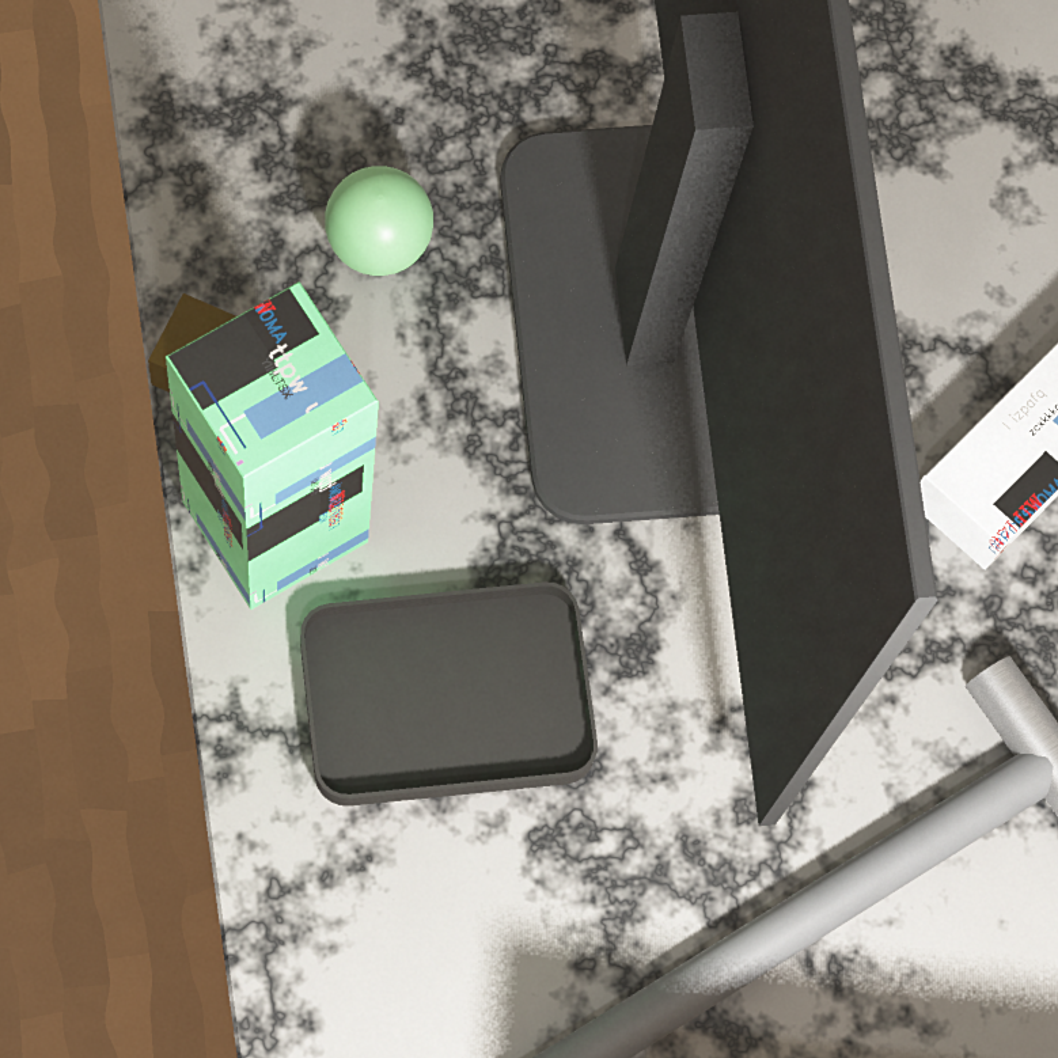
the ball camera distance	1.46 m.
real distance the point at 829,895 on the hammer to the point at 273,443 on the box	0.36 m.
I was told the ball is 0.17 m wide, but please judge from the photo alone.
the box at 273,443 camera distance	1.27 m.
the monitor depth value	1.23 m.
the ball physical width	0.06 m.
